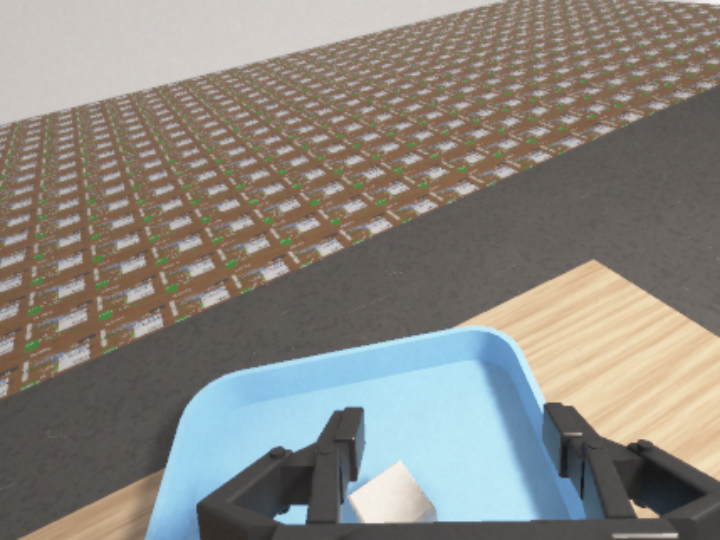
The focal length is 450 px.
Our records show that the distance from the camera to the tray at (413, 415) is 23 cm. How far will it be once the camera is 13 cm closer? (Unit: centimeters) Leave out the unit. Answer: 10
